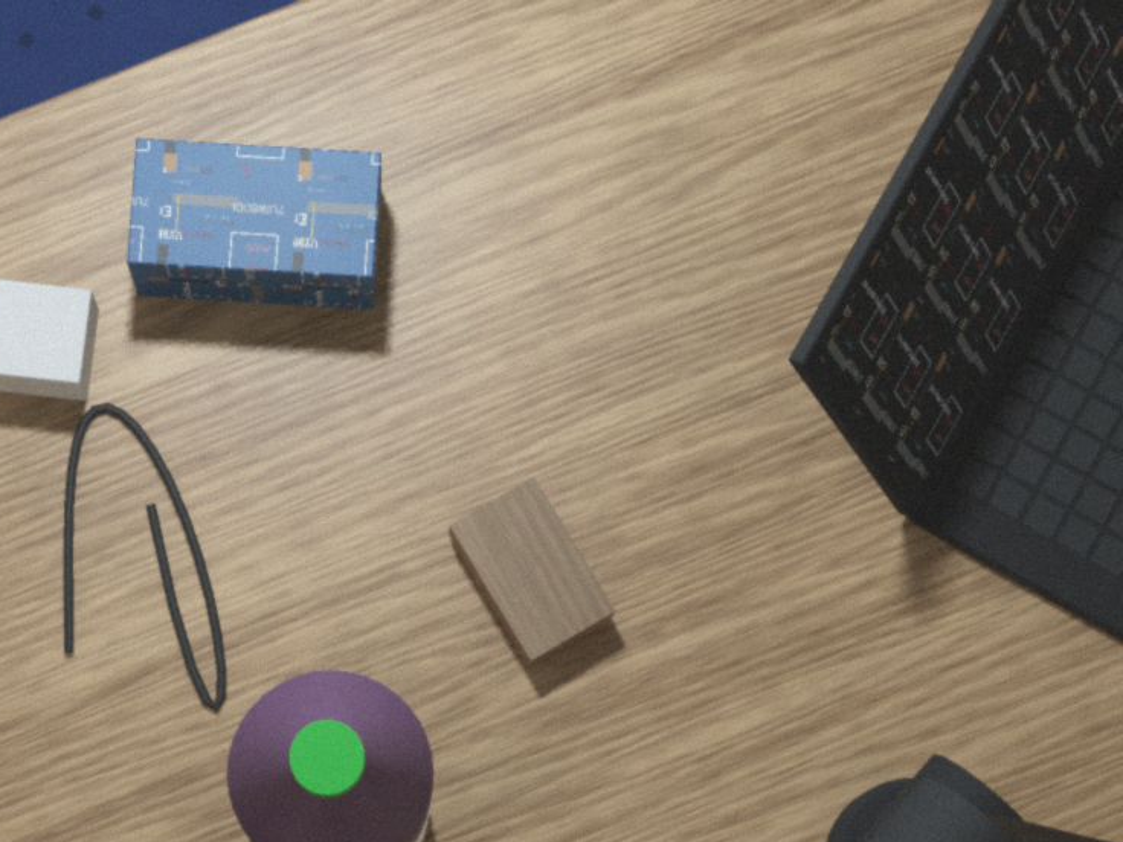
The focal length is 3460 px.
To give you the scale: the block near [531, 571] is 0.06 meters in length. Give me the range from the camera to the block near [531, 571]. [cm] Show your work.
Physical size = 6.0 cm (as stated)
Opposite edges: (490, 502), (572, 640)
Apparent size = sqrt((572 - 490)^2 + (640 - 502)^2) = 161 px
Depth = focal length * physical size / apparent size = 3460 * 6.0 / 161 = 128.9 cm
